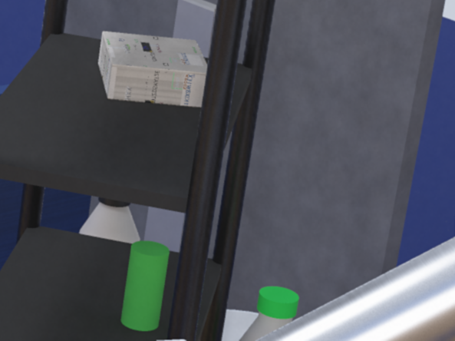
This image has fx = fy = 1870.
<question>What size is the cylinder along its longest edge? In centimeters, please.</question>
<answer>6 cm</answer>
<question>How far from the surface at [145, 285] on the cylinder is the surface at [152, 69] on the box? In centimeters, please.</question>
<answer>16 cm</answer>
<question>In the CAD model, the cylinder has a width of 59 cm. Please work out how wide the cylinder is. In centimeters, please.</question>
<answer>It looks closer to 3 cm, so I'd double-check that 59 cm.</answer>
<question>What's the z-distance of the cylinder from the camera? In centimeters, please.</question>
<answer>136 cm</answer>
